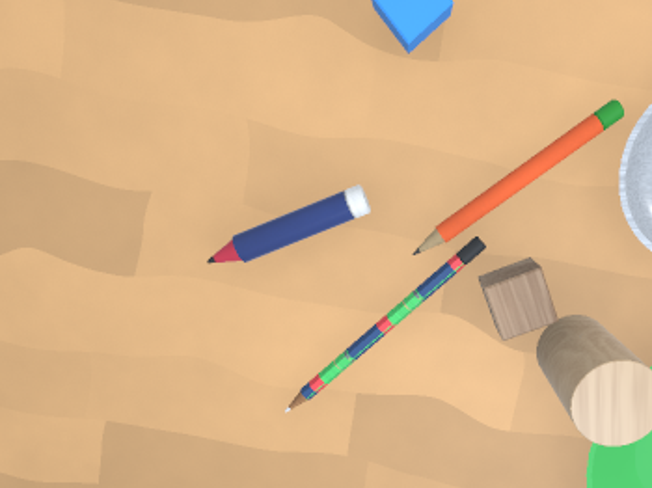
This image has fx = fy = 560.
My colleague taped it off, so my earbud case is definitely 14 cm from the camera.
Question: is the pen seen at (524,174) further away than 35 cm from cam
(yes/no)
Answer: No

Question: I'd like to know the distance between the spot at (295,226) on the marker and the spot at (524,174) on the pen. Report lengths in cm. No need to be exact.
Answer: 12 cm

